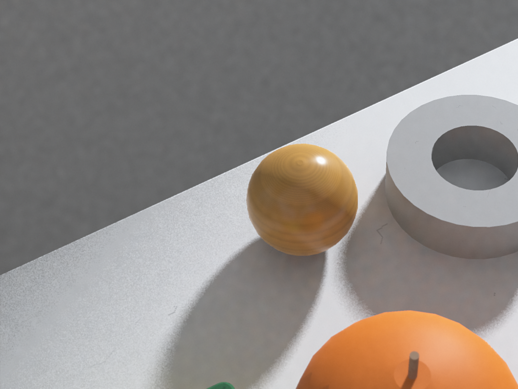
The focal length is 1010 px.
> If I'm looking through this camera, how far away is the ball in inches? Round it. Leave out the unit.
13
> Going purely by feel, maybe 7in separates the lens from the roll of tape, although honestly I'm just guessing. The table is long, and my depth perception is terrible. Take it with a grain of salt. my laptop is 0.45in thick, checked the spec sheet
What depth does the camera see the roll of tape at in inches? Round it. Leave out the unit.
14
